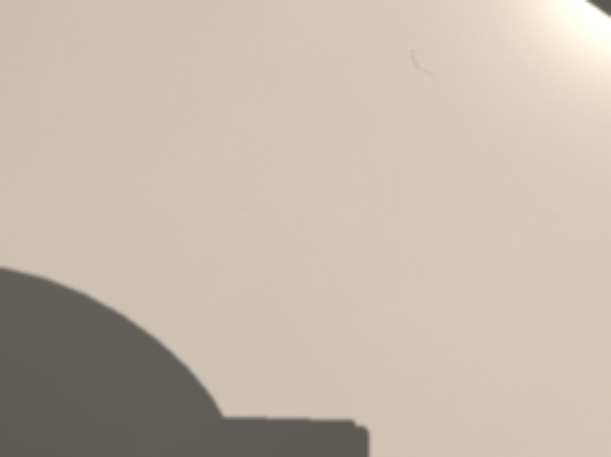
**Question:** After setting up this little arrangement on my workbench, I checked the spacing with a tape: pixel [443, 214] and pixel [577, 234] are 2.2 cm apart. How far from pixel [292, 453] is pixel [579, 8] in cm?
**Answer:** around 9.7 centimeters

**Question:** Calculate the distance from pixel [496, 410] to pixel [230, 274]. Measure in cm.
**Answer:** around 5.6 centimeters

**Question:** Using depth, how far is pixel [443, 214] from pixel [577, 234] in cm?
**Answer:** 2.2 centimeters

